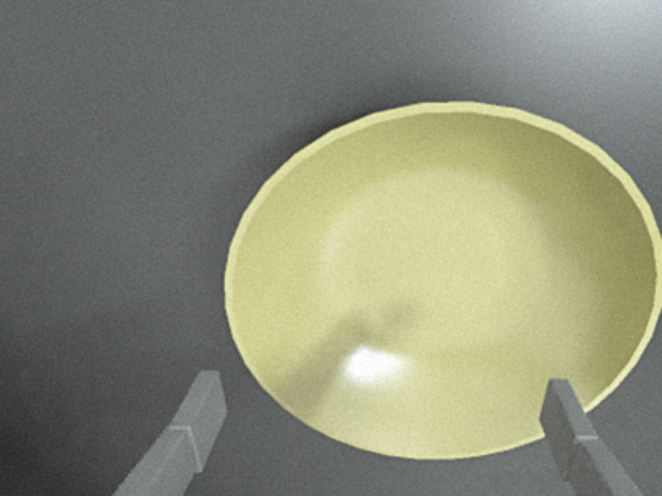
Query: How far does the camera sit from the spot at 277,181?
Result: ~15.2 centimetres
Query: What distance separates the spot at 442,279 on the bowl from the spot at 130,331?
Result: ~18.1 centimetres
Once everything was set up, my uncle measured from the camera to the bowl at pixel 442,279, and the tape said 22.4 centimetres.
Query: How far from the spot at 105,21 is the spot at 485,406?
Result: ~26.3 centimetres
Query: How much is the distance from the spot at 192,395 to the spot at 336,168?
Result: ~10 centimetres
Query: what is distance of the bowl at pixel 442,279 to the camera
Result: 22.4 centimetres
